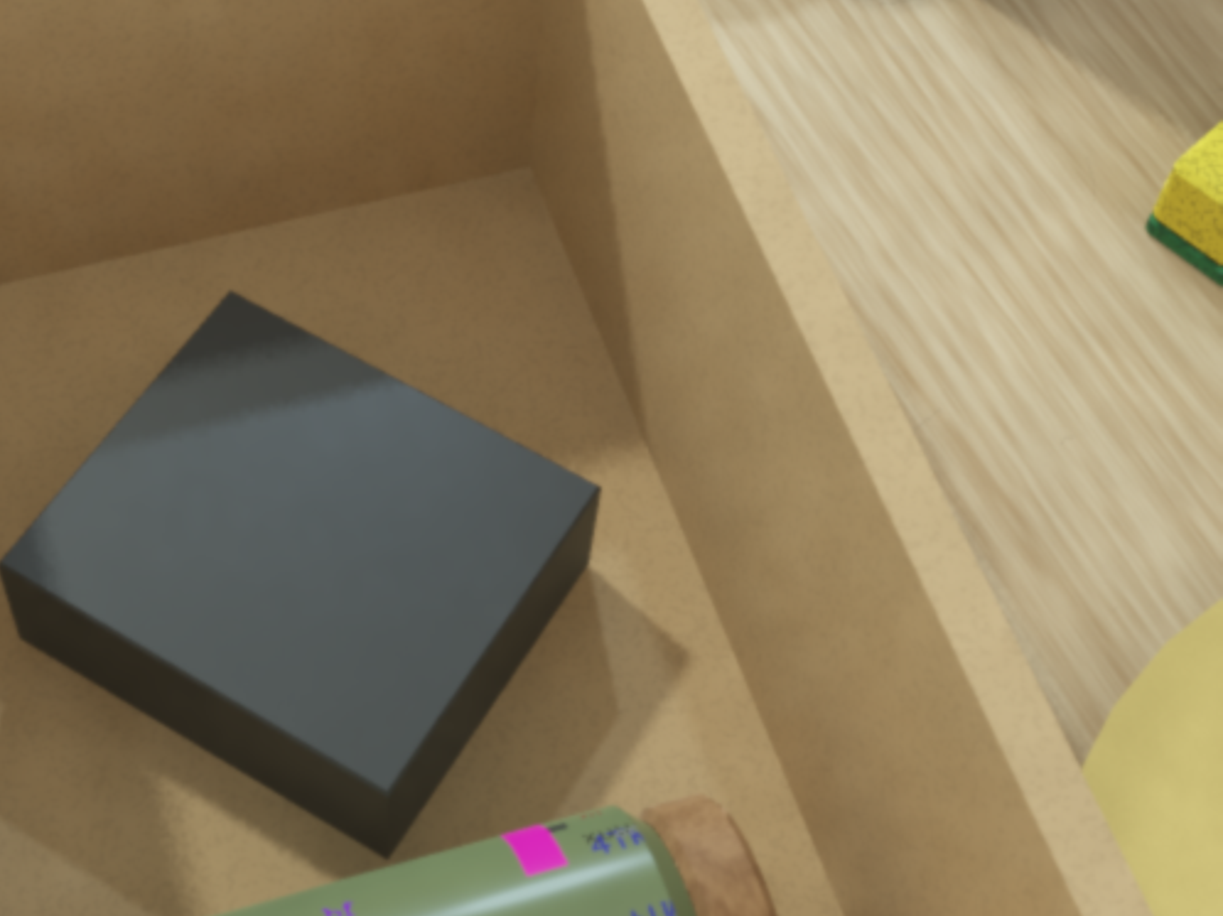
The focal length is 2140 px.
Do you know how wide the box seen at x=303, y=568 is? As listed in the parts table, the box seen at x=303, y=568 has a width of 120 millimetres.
120 millimetres.
